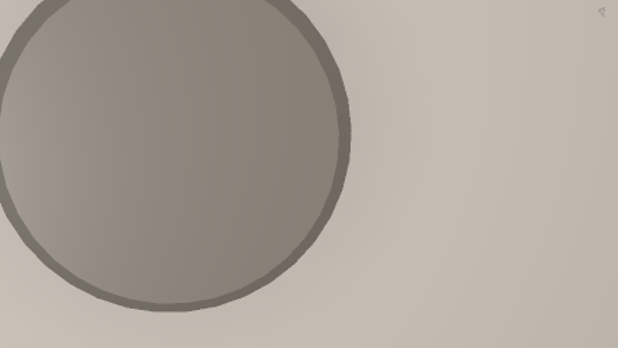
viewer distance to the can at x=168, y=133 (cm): 15.3
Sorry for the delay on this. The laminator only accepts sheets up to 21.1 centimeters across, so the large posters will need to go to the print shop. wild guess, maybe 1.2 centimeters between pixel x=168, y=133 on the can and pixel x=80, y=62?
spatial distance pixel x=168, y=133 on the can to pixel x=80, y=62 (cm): 2.4
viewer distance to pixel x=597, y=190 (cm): 21.6
